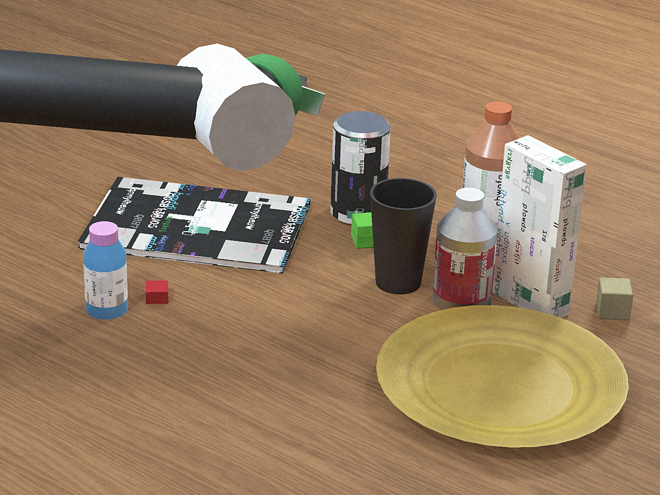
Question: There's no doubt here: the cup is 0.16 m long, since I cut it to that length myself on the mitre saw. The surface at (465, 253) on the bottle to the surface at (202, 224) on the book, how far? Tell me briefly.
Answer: I get 0.43 m.

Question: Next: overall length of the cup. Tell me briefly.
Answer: It's 0.16 m, as stated.

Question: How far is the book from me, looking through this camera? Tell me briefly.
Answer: 2.58 m from the camera.

